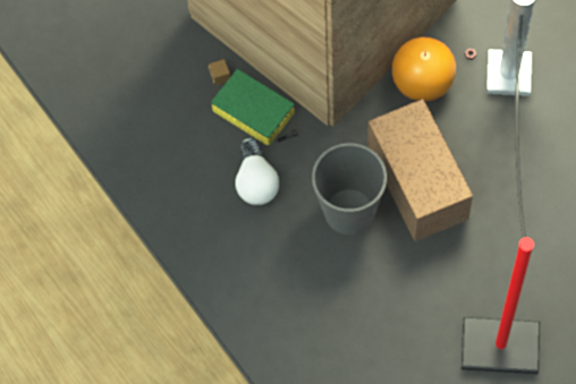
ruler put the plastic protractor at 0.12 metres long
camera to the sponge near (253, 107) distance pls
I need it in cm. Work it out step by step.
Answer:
Physical span ~ 9.7 cm
Edge pixels: (222, 88), (284, 126)
Apparent span = sqrt((284 - 222)**2 + (126 - 88)**2) = 73 px
Focal length ~ 1740 px
Distance from the camera = focal length * physical span / apparent span = 1740 * 9.7 / 73 = 231.2 cm
